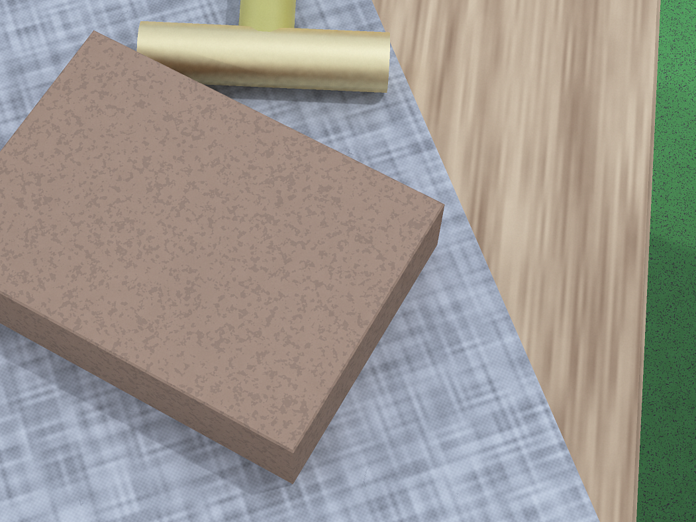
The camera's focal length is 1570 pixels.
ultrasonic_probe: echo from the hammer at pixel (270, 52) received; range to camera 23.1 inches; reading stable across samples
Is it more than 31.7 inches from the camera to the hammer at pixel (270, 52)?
no
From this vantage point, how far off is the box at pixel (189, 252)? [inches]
roughly 21.1 inches
